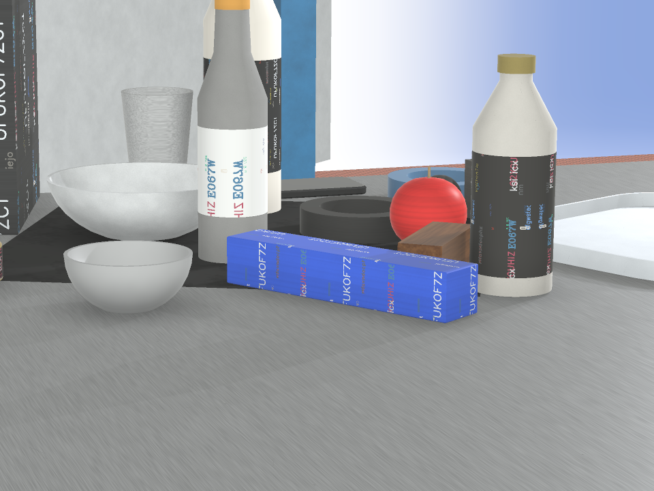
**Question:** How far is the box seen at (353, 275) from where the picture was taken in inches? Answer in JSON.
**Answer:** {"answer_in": 56}

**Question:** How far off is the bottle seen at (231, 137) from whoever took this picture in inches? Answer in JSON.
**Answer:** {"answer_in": 61.3}

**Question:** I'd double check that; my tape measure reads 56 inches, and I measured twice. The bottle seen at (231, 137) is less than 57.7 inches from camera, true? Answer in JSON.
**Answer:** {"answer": true}

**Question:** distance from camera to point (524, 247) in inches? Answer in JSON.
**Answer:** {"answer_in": 52.4}

